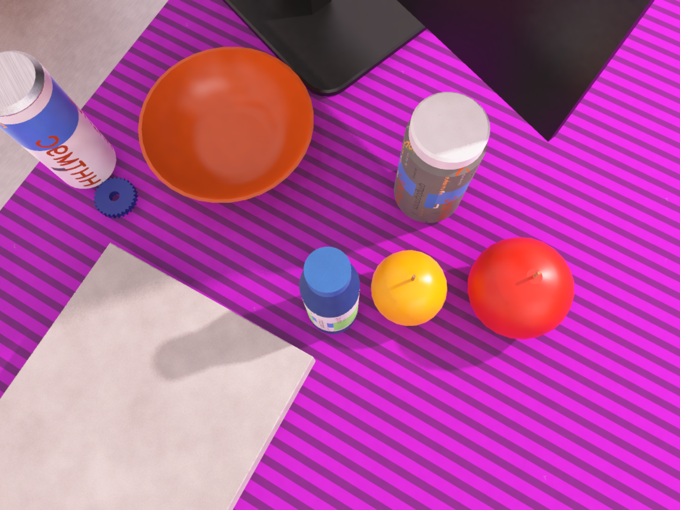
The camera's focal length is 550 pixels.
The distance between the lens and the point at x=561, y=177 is 50.2cm.
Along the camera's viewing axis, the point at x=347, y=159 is 51cm out.
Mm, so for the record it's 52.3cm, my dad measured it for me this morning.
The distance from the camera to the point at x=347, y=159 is 52.3cm.
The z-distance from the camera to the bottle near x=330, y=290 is 34.9cm.
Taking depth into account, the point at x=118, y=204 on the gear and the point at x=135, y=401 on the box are 18.3cm apart.
